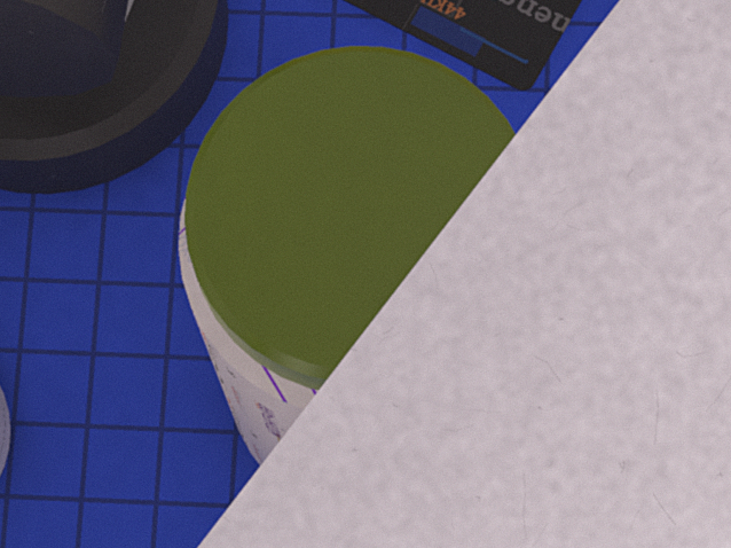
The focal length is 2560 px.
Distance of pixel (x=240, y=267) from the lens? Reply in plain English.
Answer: The camera is 49.5 centimeters from pixel (x=240, y=267).
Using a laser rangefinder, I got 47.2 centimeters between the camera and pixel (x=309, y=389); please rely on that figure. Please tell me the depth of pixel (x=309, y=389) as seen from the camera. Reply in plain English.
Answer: That's 47.2 centimeters.
